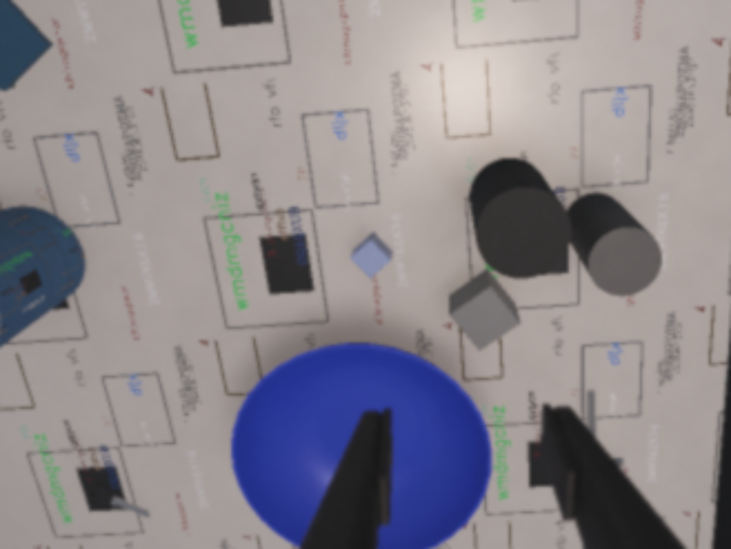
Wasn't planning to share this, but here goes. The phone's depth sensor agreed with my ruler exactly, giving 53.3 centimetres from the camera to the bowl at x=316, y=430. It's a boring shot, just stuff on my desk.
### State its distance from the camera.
53.3 centimetres

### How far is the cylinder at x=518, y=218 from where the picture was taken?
37.1 centimetres

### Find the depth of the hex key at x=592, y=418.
50.3 centimetres

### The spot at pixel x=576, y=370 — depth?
49.7 centimetres

